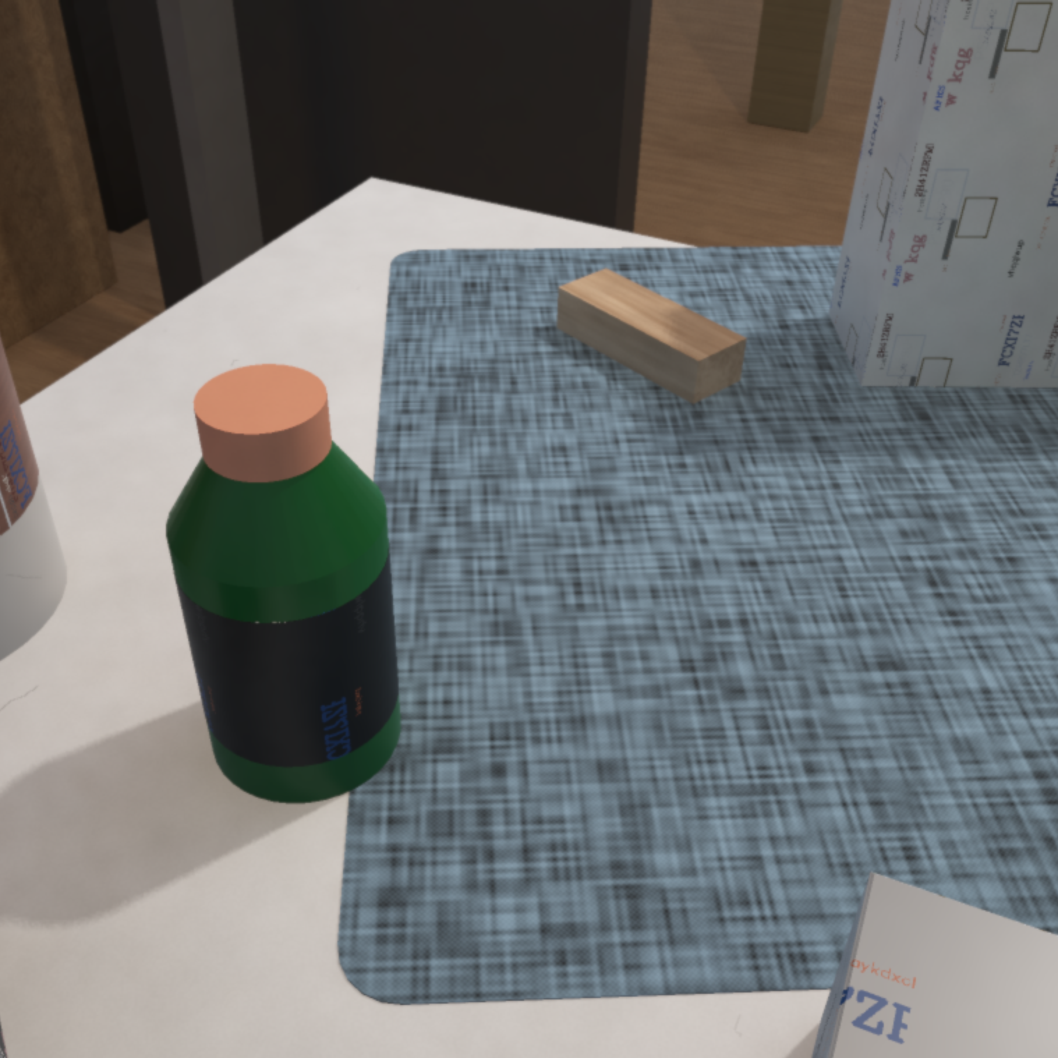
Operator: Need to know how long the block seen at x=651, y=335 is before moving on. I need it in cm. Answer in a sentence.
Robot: I'd say 8.9 cm.
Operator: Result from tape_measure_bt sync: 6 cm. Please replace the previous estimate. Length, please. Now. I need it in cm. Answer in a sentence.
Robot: You said it's 6 cm.
